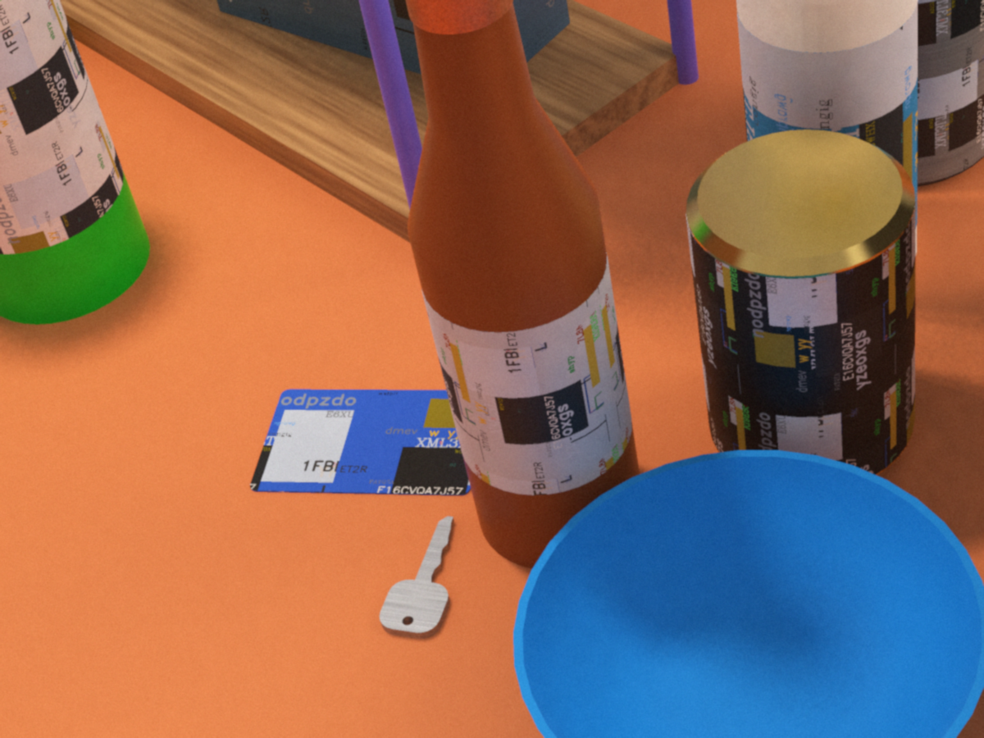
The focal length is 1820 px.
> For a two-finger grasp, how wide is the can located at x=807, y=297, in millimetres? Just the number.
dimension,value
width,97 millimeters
97
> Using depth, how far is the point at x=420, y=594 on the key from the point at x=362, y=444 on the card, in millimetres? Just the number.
111
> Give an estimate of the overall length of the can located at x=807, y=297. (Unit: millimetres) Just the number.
148
